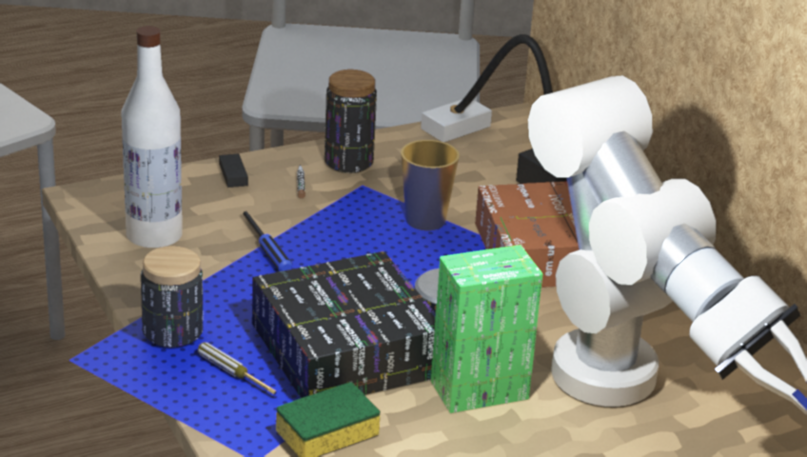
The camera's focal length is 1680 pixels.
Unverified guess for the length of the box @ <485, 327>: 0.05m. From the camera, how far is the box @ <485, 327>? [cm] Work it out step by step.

Real size ≈ 19.1 cm
Edges: (480, 407), (492, 249)
Apparent size = √((492 - 480)² + (407 - 249)²) = 158 px
Depth = focal length × real size / apparent size = 1680 × 19.1 / 158 = 203.1 cm
